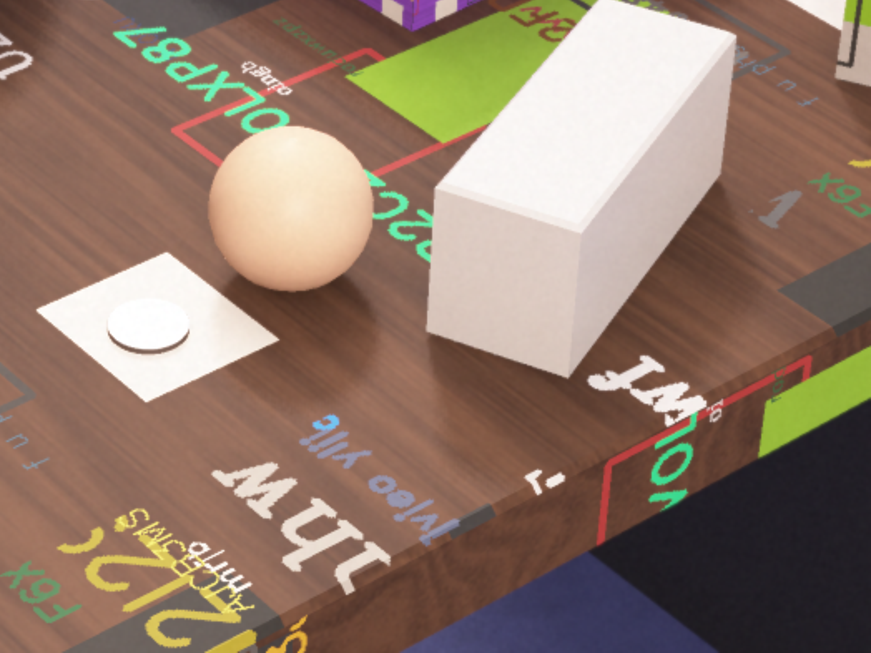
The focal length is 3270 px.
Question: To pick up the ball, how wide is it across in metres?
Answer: roughly 0.039 meters

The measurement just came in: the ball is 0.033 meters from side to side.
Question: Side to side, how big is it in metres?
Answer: 0.033 meters

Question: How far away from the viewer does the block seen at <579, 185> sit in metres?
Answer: roughly 0.643 meters

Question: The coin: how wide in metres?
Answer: roughly 0.016 meters

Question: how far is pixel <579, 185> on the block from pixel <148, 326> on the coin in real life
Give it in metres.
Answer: roughly 0.092 meters

